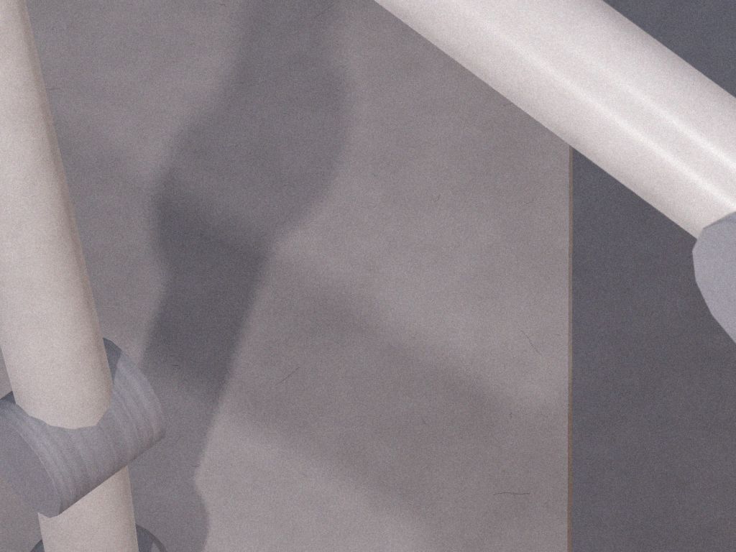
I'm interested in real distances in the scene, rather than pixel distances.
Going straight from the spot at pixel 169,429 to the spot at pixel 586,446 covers 89.5cm.
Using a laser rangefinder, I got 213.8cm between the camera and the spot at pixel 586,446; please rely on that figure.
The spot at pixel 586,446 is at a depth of 213.8cm.
